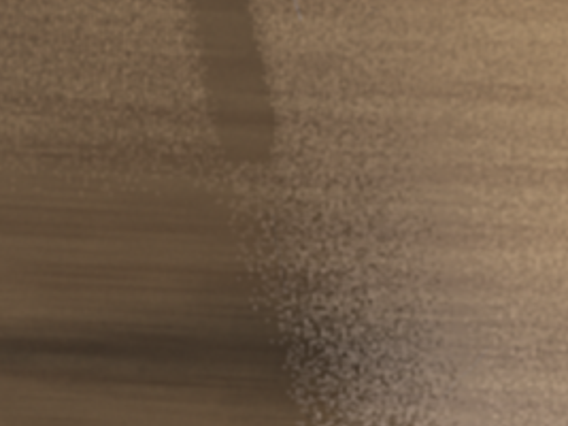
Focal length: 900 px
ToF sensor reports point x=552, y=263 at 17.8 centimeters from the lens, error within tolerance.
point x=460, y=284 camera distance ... 17.6 centimeters
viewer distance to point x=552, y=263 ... 17.8 centimeters
